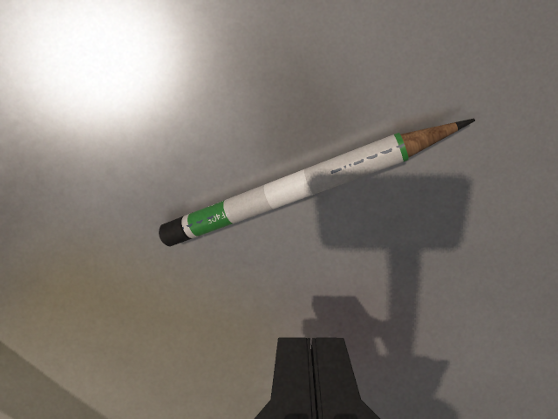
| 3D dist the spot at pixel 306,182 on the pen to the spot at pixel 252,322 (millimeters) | 105 |
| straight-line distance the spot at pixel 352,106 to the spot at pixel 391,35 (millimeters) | 25 |
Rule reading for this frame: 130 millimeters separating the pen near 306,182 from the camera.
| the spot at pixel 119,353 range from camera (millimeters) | 224 |
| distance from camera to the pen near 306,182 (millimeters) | 130 |
